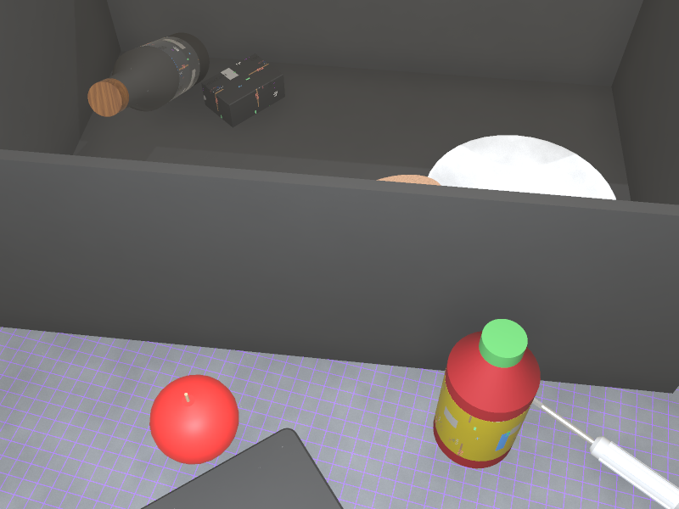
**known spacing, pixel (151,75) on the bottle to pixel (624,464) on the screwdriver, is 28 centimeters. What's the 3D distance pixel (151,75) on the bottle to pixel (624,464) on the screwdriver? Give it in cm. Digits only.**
28

